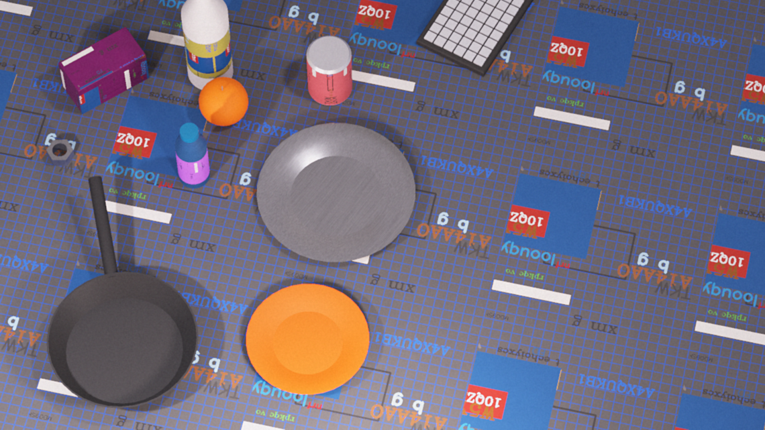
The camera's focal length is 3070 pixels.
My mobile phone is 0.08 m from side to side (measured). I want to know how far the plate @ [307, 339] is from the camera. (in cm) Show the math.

Physical size ~ 19.4 cm
Edge pixels: (246, 339), (368, 339)
Size in the image = 368 - 246 = 122 px
Distance from the camera = focal length * physical size / size in the image = 3070 * 19.4 / 122 = 488.2 cm
